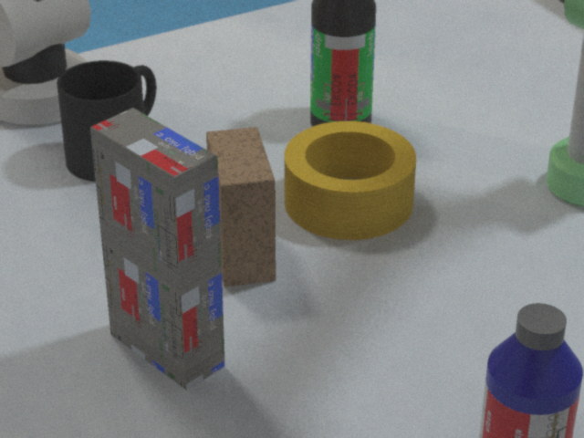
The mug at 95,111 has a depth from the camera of 44.7 inches.
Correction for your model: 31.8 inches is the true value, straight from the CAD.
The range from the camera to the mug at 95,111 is 31.8 inches.
